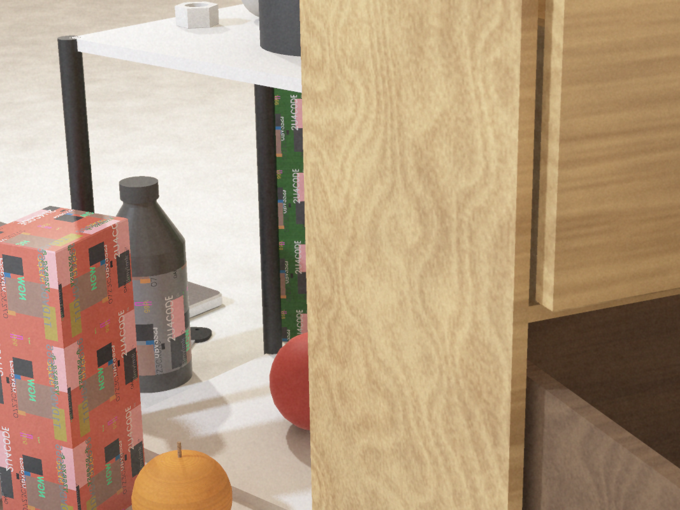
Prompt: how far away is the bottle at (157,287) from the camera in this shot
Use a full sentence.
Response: Along the camera's viewing axis, the bottle at (157,287) is 107.7 cm out.

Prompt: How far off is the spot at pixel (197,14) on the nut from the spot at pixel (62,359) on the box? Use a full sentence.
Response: As the crow flies, the spot at pixel (62,359) on the box to the spot at pixel (197,14) on the nut is 25.8 cm.

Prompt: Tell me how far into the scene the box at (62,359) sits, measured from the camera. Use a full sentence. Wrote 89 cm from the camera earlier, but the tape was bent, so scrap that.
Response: Along the camera's viewing axis, the box at (62,359) is 85.1 cm out.

